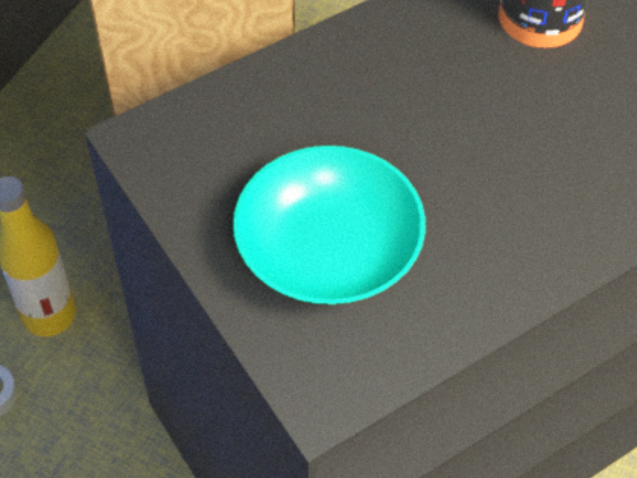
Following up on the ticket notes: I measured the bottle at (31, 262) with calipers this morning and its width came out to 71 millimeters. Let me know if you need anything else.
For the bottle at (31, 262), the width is 71 millimeters.
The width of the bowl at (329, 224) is 161 millimeters.
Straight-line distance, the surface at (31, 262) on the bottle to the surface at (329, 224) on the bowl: 567 millimeters.
